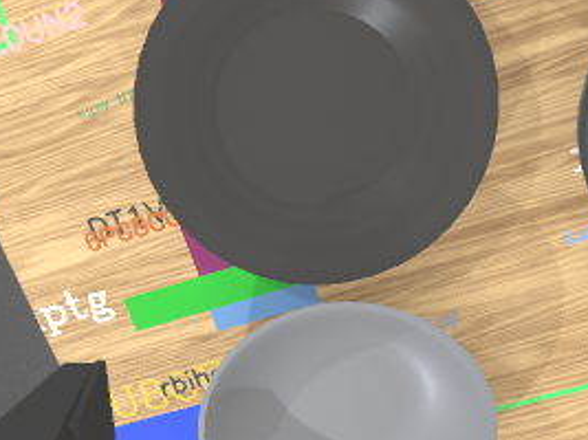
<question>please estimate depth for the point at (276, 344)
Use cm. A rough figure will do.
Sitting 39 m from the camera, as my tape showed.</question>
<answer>I think there's been a mix-up: it looks like 39 centimeters, not 39 m.</answer>
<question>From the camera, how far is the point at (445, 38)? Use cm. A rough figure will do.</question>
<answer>Somewhere near 34 centimeters.</answer>
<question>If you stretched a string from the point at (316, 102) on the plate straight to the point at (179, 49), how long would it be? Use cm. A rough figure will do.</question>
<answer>Just about 7 centimeters.</answer>
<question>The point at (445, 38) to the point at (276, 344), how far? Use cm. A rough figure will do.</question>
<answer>Close to 17 centimeters.</answer>
